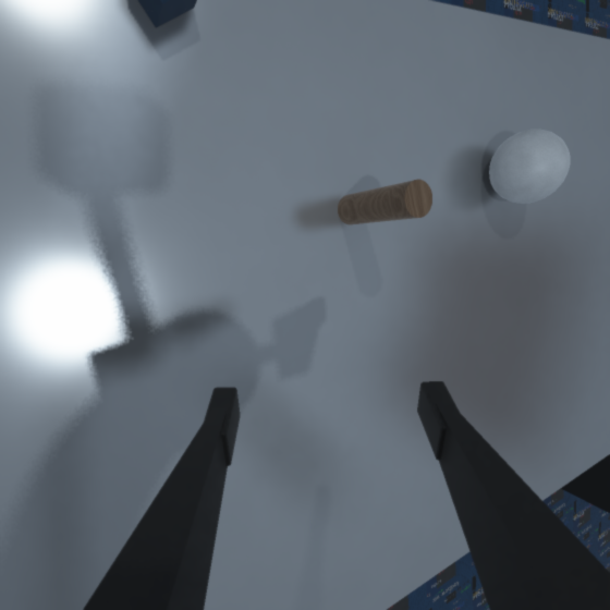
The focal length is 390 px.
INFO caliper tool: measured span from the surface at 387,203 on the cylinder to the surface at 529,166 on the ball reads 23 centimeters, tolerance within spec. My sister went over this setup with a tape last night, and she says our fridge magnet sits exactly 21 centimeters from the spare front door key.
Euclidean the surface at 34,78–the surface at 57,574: 40 centimeters
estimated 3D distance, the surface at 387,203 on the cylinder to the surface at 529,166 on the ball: 23 centimeters
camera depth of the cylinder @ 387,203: 35 centimeters
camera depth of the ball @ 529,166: 46 centimeters
